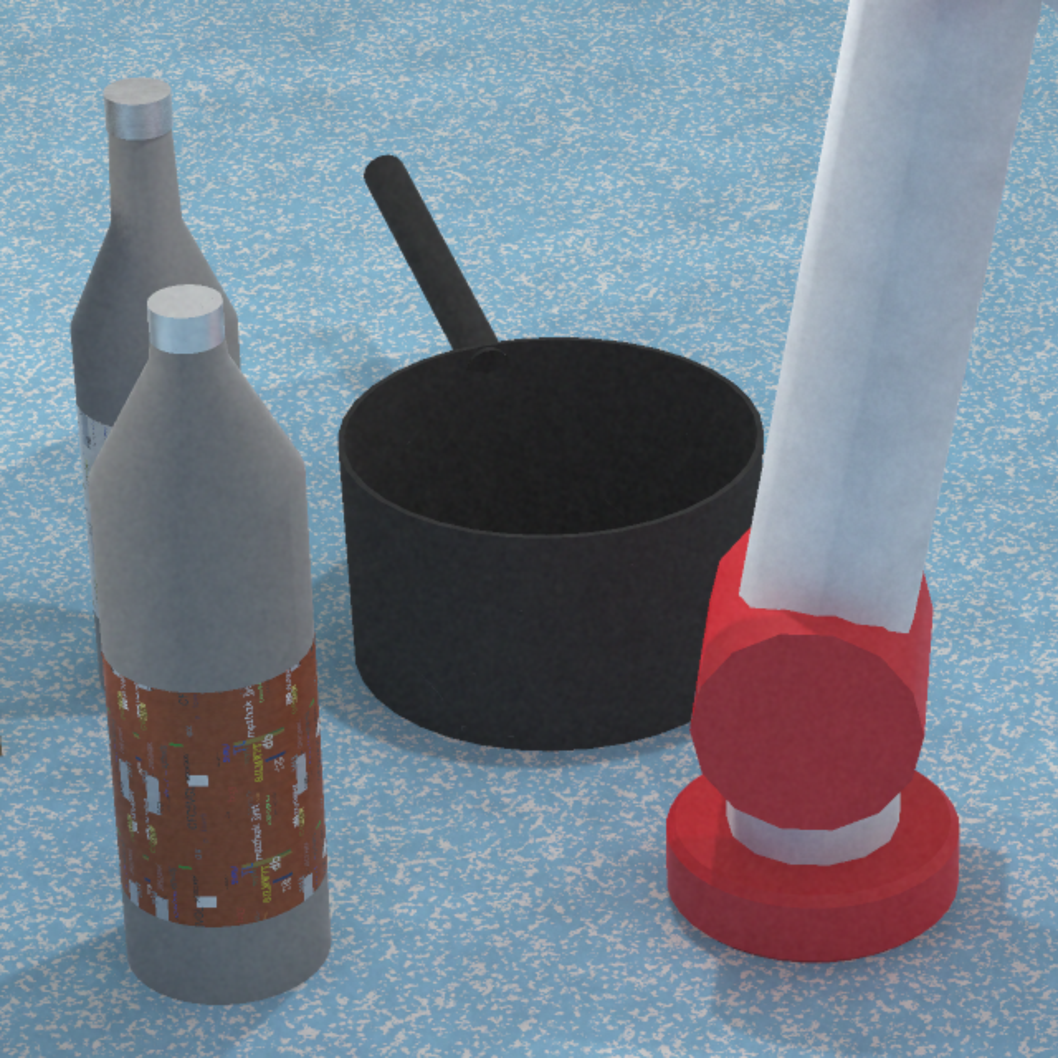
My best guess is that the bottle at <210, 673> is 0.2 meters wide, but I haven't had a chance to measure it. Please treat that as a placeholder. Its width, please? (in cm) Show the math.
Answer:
Distance ≈ 183.9 cm
Endpoints: (102, 651), (313, 637)
Apparent size = √((313 - 102)² + (651 - 637)²) = 211 px
Focal length ≈ 4480 px
Physical size = distance · apparent size / focal length = 183.9 · 211 / 4480 = 8.7 cm
